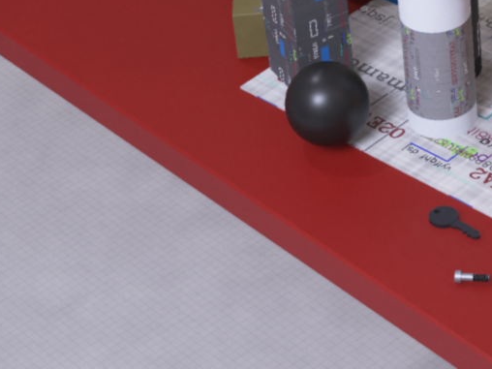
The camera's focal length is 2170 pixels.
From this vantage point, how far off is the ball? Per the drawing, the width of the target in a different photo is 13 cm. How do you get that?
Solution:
Real size ~ 5.5 cm
Opposite edges: (290, 85), (365, 123)
Size in the image = sqrt((365 - 290)**2 + (123 - 85)**2) = 84 px
Distance from the camera = focal length * real size / size in the image = 2170 * 5.5 / 84 = 142.1 cm
